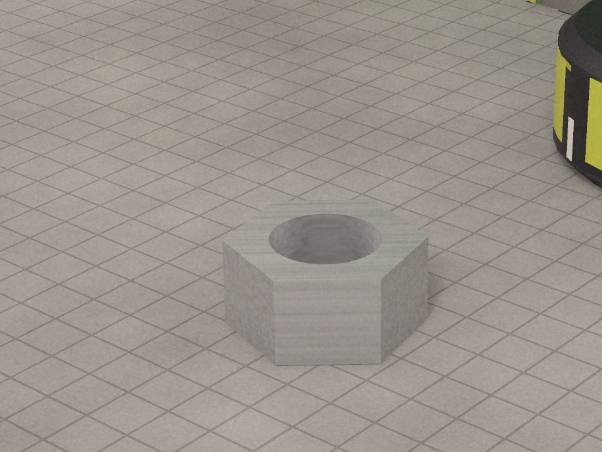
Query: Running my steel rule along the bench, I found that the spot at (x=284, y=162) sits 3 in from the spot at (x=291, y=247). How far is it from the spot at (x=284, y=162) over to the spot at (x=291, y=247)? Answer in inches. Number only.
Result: 3
